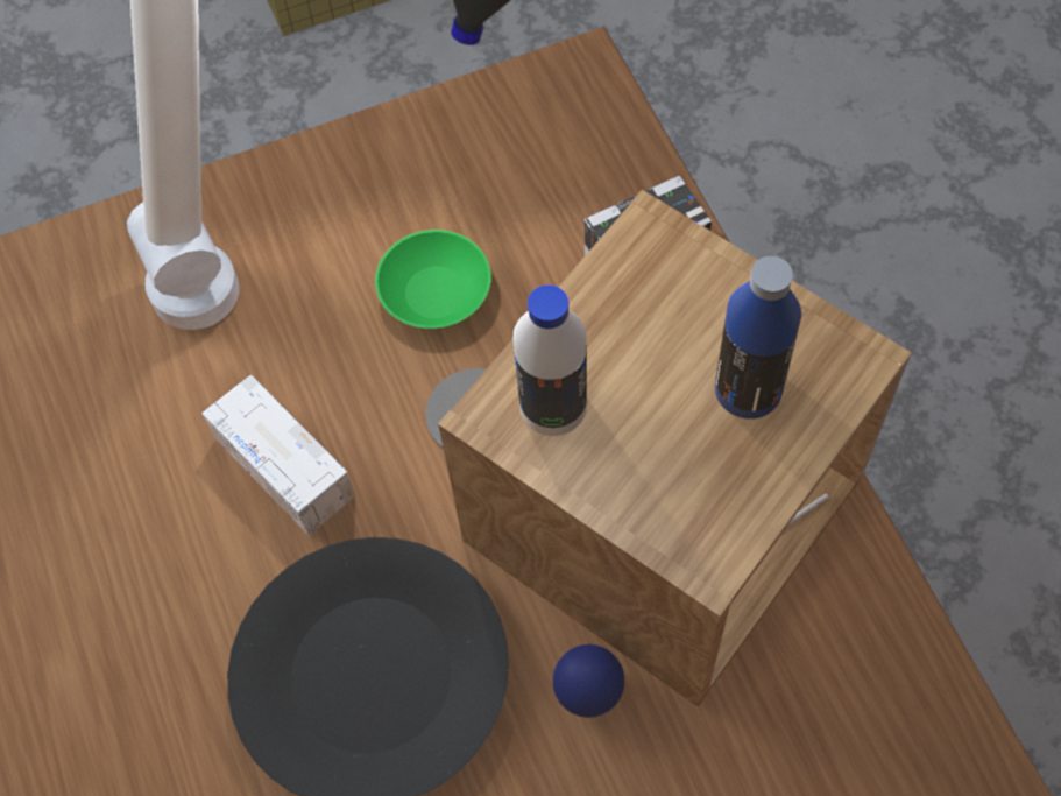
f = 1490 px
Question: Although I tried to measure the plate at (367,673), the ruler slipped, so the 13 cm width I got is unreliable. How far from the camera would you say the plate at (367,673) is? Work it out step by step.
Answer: True size ≈ 25.9 cm
Opposite edges: (266, 774), (468, 572)
Size in pixels = √((468 - 266)² + (774 - 572)²) = 286 px
Depth = focal length · true size / size in pixels = 1490 · 25.9 / 286 = 134.9 cm
